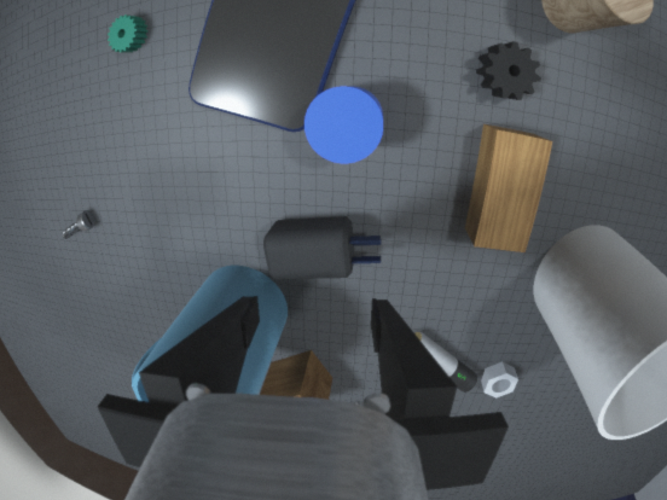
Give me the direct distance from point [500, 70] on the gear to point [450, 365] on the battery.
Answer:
194 mm.
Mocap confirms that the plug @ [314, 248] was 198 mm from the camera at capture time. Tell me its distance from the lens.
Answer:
198 mm.
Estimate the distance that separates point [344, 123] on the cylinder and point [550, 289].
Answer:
165 mm.
